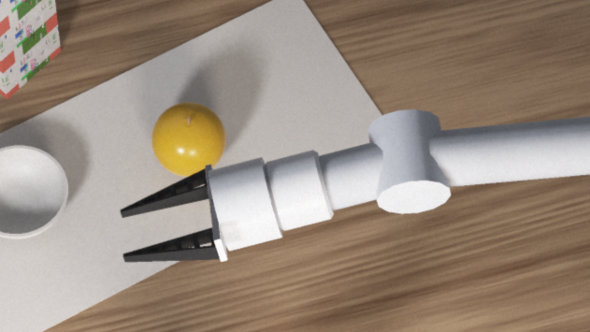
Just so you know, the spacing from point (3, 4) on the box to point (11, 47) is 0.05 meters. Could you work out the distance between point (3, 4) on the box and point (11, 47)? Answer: 0.05 meters
